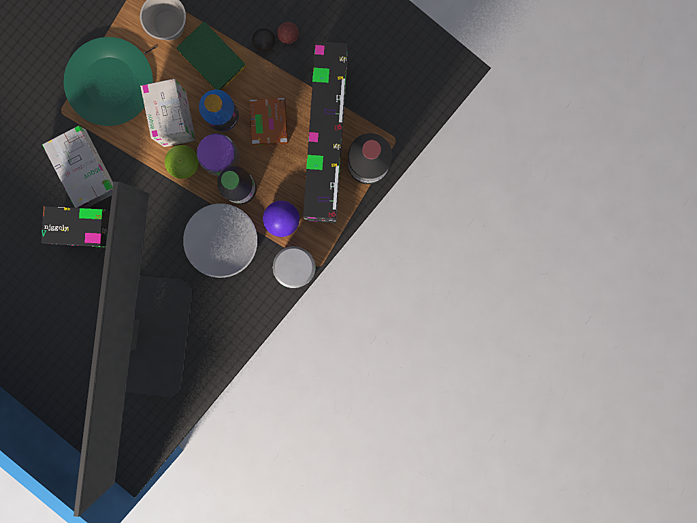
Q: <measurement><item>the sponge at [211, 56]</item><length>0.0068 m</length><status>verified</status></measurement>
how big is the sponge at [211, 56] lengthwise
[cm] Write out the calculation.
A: 0.0068 m can't be right, so I'll go by the picture.
Depth ≈ 242.5 cm
Endpoints: (190, 35), (233, 79)
Size in pixels = √((233 − 190)² + (79 − 35)²) = 62 px
Focal length ≈ 1320 px
Real size = depth × size in pixels ÷ focal length = 242.5 × 62 ÷ 1320 = 11.4 cm
